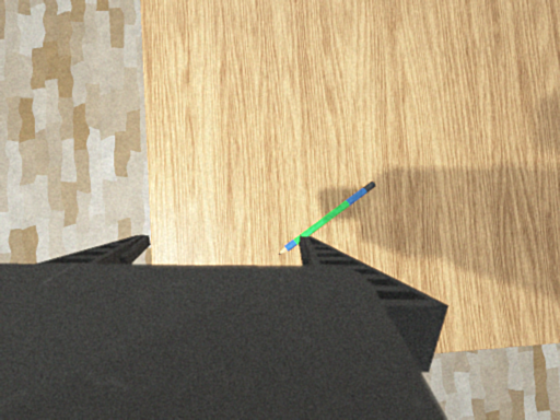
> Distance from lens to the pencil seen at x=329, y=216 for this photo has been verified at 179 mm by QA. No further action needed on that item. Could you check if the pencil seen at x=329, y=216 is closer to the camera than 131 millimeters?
nope
